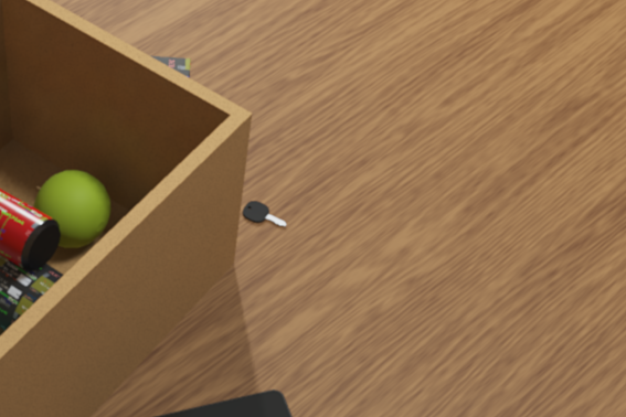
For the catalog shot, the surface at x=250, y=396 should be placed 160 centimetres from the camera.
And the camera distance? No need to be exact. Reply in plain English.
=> About 124 centimetres.
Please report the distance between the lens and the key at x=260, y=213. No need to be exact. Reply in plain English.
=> The depth is 139 centimetres.
